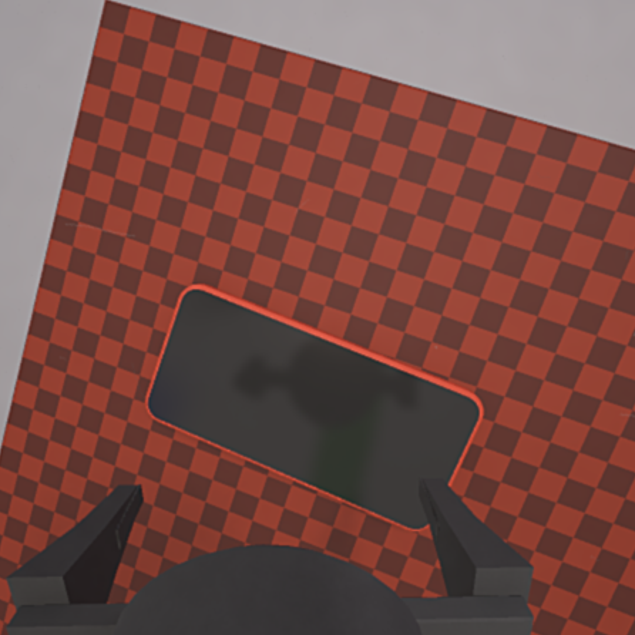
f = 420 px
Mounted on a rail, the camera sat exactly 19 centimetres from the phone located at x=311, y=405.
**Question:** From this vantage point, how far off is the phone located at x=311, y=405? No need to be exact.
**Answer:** 19 centimetres

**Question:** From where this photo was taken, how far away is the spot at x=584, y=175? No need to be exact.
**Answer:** 17 centimetres

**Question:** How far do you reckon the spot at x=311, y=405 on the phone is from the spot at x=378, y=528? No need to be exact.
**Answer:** 7 centimetres

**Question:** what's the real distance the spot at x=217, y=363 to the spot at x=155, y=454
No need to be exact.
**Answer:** 6 centimetres

